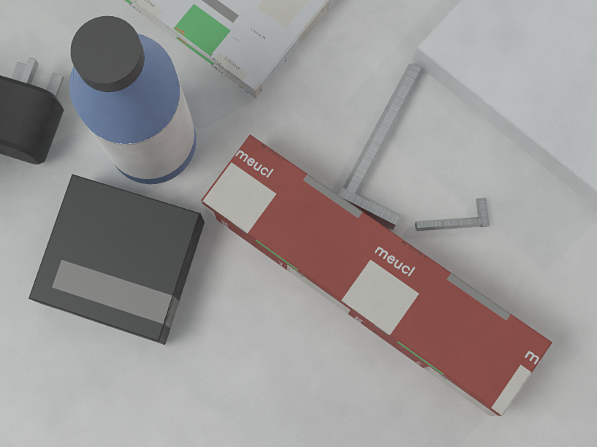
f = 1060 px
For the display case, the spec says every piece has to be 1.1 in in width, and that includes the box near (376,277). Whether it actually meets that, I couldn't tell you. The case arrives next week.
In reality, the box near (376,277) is 1.8 in wide.
